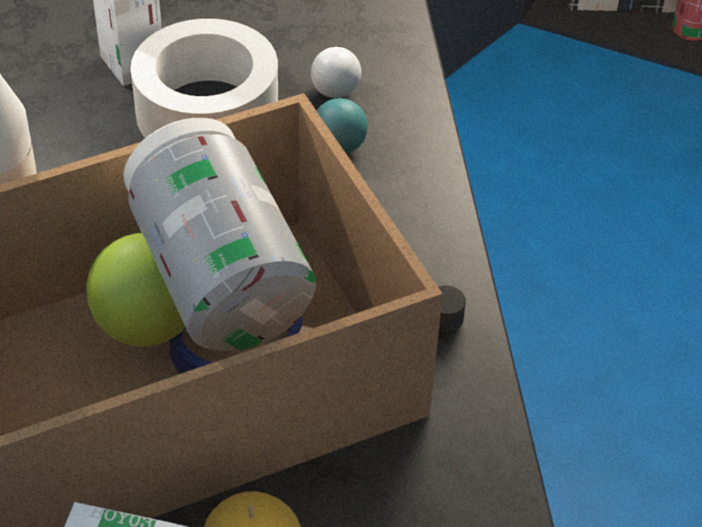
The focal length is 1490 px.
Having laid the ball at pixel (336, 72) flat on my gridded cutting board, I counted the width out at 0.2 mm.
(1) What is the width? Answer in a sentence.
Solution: About 39 mm, going by the photo. Is 0.2 mm a typo?
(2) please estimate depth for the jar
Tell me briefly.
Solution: Approximately 868 mm.
